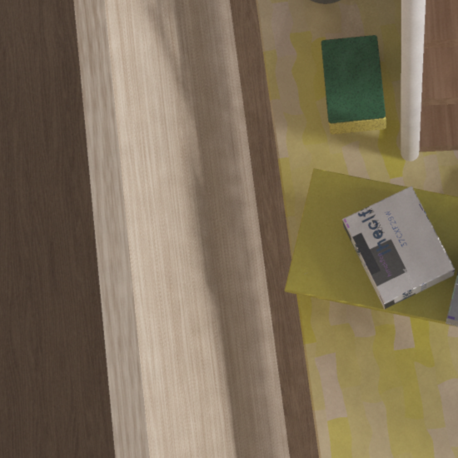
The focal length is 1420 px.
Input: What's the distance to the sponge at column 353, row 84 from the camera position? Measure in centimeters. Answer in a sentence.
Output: The sponge at column 353, row 84 has a depth from the camera of 138 cm.
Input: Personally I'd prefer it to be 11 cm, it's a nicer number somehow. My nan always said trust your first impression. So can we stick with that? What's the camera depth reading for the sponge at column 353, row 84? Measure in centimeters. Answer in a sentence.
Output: Relative to the camera, the sponge at column 353, row 84 sits at a depth of 138 cm.
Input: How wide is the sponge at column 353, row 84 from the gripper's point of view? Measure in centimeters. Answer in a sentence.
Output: Edge to edge, the sponge at column 353, row 84 spans 6 cm.
